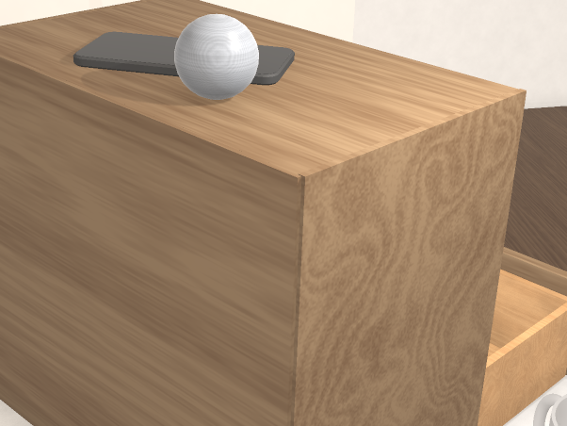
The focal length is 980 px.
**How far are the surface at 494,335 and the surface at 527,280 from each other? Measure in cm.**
My estimate is 7.8 cm.

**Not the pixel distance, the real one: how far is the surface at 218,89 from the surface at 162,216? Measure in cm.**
~9.3 cm

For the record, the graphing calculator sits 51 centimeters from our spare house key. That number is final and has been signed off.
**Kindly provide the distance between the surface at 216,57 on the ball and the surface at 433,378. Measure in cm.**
About 30.3 cm, straight-line.

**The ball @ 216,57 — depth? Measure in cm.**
63.7 cm from the camera.

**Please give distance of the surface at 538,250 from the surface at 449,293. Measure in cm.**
Around 225 cm.

